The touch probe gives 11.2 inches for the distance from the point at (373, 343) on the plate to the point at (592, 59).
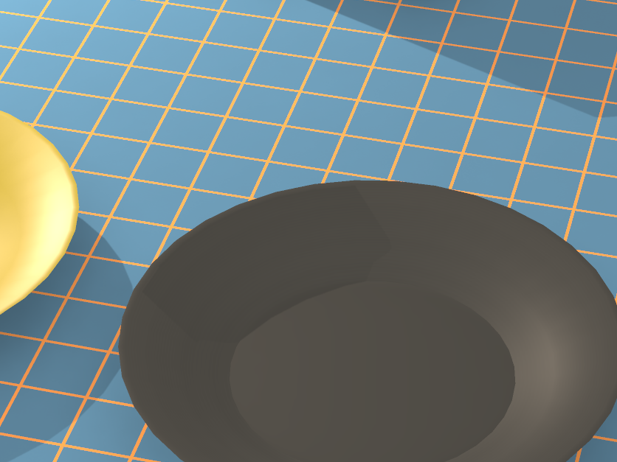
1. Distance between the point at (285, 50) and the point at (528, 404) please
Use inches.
Straight line: 13.1 inches.
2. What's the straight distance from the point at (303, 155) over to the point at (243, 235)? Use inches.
I get 4.1 inches.
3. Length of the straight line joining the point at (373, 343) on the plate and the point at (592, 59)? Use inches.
It's 11.2 inches, as stated.
